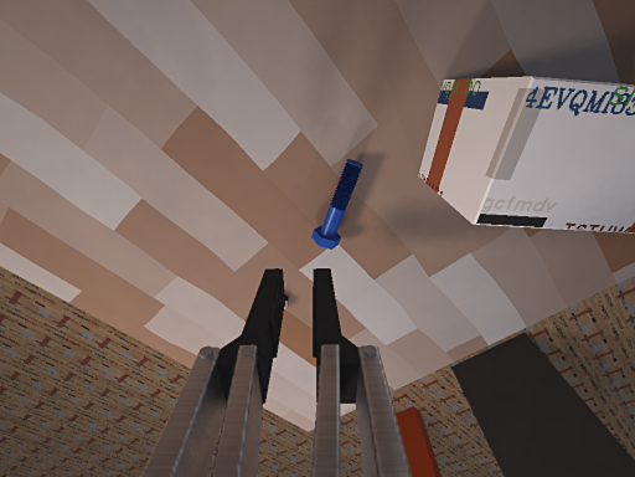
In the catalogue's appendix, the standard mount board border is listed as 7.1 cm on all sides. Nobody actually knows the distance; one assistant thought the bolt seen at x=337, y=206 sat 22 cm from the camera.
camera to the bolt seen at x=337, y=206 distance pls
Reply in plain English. It's about 18.3 cm away.
